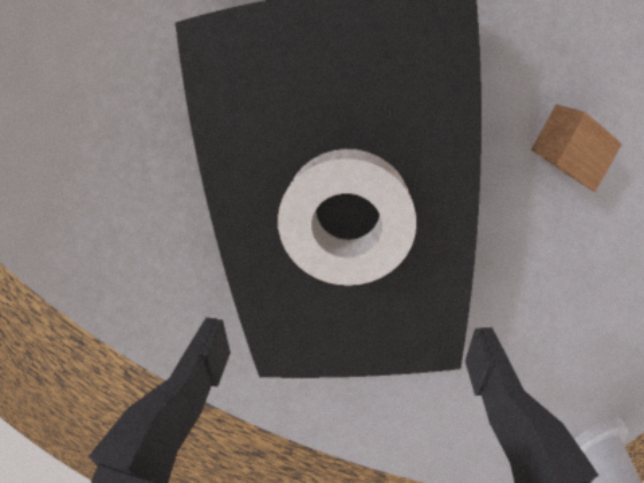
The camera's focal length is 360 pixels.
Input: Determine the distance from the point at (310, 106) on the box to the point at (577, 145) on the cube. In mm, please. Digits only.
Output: 146
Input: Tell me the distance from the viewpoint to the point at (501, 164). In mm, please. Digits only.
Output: 204
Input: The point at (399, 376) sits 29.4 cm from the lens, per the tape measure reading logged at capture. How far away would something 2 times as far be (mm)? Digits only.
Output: 588
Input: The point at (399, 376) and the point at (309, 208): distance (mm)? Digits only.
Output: 202
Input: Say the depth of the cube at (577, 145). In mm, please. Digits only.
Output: 159
